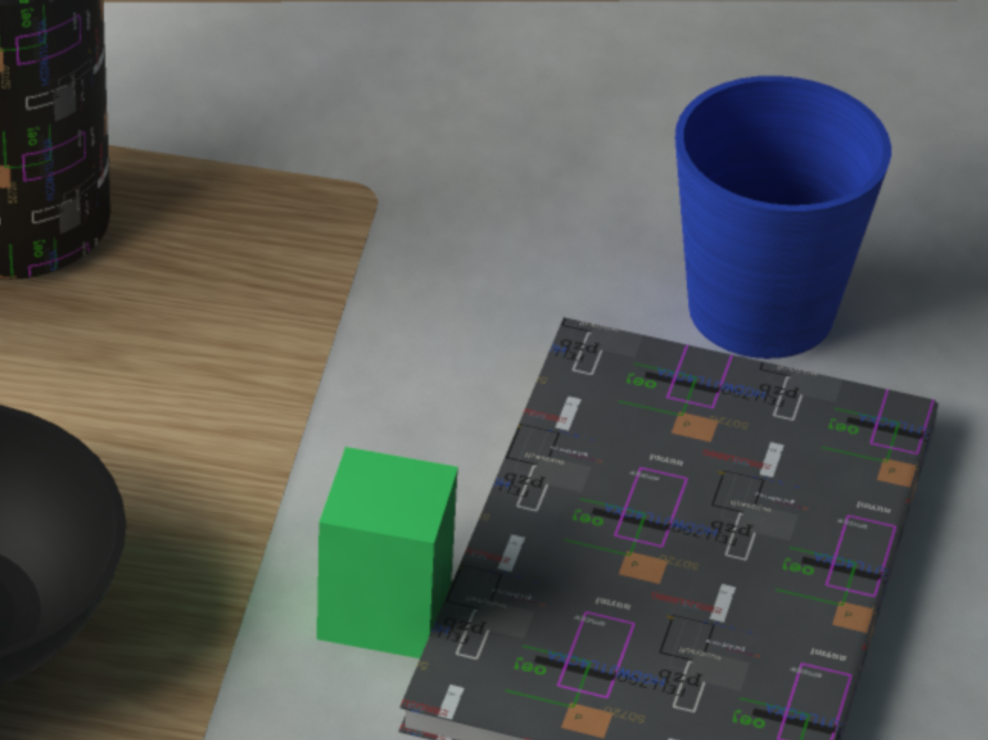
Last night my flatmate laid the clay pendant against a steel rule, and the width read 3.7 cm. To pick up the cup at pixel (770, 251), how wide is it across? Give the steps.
Depth ~ 128.6 cm
Opposite edges: (679, 185), (860, 245)
Apparent size = sqrt((860 - 679)**2 + (245 - 185)**2) = 191 px
Focal length ~ 3630 px
True size = depth * apparent size / focal length = 128.6 * 191 / 3630 = 6.8 cm
